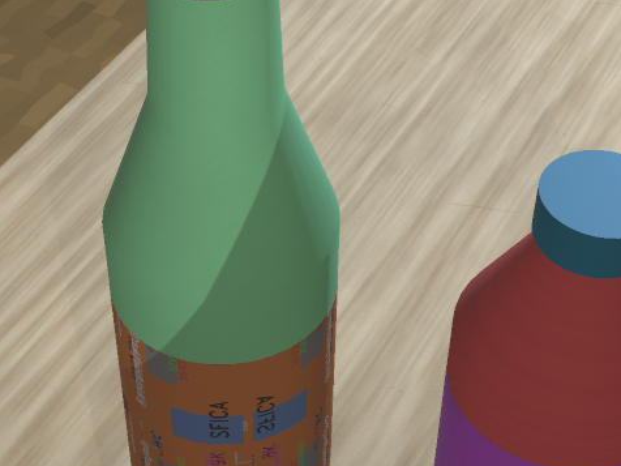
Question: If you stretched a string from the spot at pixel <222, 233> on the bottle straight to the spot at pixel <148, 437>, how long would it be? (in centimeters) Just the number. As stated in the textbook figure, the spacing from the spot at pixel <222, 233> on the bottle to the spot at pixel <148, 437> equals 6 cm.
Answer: 6

